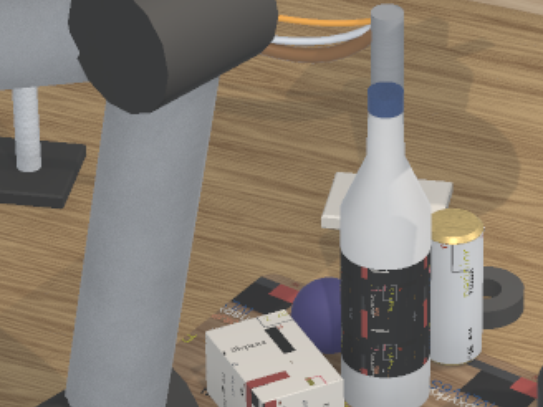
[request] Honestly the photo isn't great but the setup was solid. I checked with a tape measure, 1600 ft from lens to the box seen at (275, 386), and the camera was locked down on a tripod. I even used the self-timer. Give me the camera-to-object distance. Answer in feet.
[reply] Roughly 10.8 ft. The 1600 ft figure must have the wrong number or unit.
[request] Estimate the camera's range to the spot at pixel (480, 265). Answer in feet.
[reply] 11 ft
